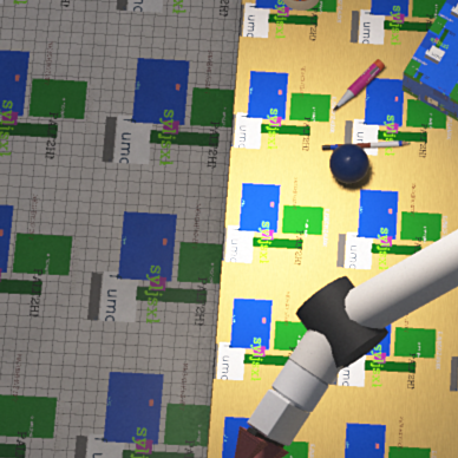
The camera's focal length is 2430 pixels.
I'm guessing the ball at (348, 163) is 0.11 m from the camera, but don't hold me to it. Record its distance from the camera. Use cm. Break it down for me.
True size ≈ 5.4 cm
Opposite edges: (329, 162), (368, 162)
Size in the image = 368 − 329 = 39 px
Depth = focal length × true size / size in the image = 2430 × 5.4 / 39 = 336.5 cm
